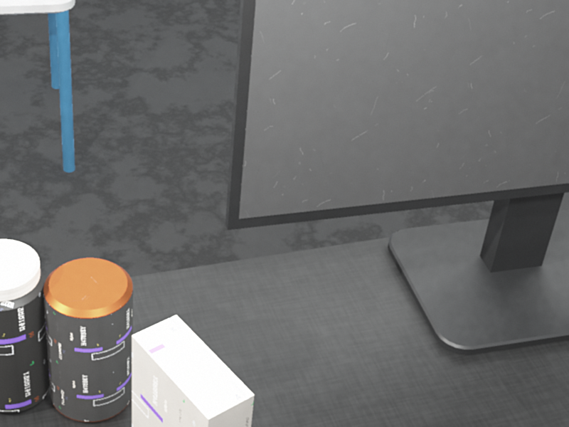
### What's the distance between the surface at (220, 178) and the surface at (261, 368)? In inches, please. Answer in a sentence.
It's about 68.9 inches.

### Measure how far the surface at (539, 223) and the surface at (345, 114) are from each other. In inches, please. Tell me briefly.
roughly 10.3 inches

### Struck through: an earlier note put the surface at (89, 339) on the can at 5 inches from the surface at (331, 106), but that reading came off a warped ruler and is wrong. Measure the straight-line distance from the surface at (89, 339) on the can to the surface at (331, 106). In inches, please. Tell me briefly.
Somewhere around 10.1 inches.

